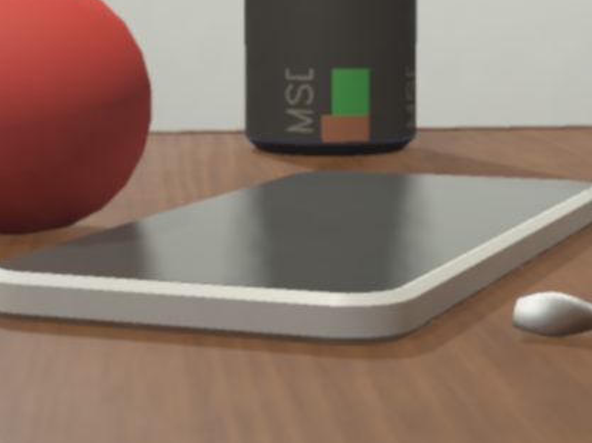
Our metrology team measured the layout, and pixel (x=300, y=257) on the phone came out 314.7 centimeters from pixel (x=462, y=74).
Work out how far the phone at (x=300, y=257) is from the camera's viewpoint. about 31.8 centimeters
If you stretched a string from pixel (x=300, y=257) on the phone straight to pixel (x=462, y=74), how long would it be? 314.7 centimeters
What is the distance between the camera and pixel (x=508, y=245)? about 34.1 centimeters
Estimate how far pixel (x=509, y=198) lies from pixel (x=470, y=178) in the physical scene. about 3.6 centimeters
